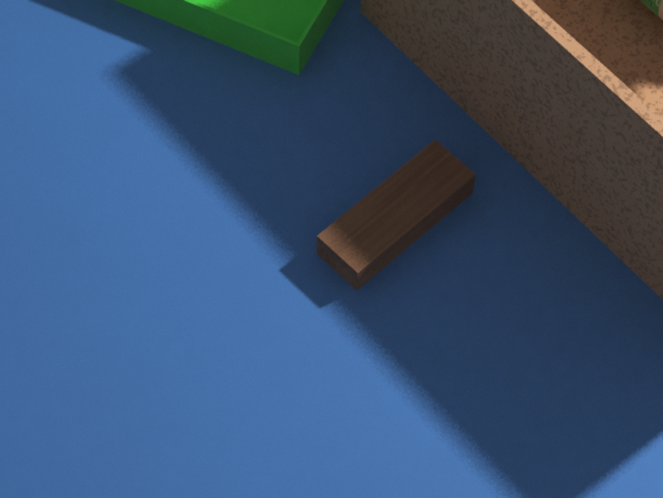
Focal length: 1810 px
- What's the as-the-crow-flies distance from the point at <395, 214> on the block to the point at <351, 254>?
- Roughly 1.3 inches.
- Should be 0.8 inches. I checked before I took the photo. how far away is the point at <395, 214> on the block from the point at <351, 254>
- 0.8 inches.
